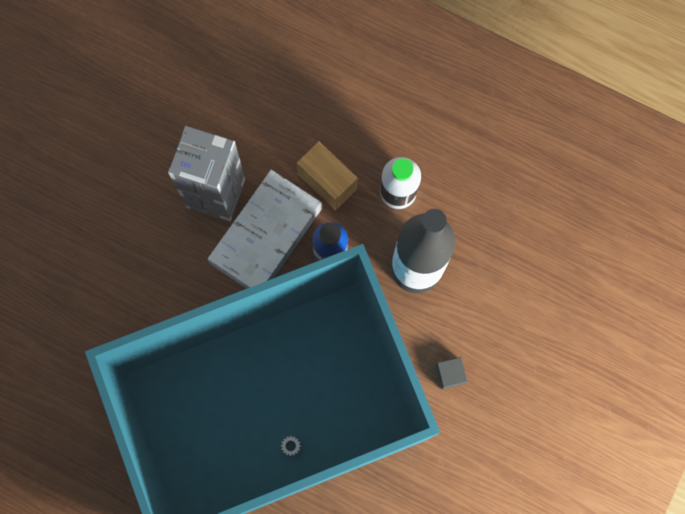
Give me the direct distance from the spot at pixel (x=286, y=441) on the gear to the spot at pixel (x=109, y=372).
~0.28 meters
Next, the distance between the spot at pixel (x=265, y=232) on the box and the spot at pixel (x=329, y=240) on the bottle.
~0.13 meters
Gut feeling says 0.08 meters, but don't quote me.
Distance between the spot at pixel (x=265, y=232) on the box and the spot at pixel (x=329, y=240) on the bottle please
~0.13 meters
